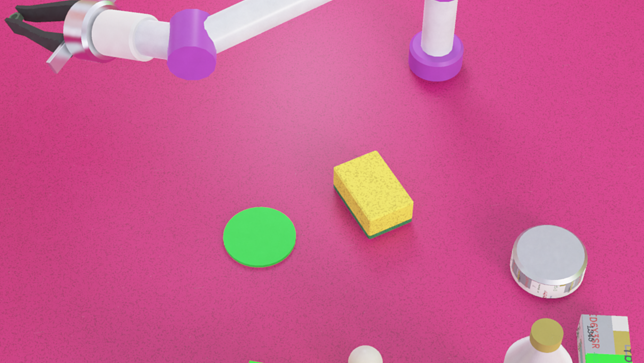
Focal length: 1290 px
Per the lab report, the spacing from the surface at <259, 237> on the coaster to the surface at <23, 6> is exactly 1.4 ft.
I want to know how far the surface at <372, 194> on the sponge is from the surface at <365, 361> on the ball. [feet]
0.8
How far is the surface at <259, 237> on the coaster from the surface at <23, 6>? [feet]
1.4
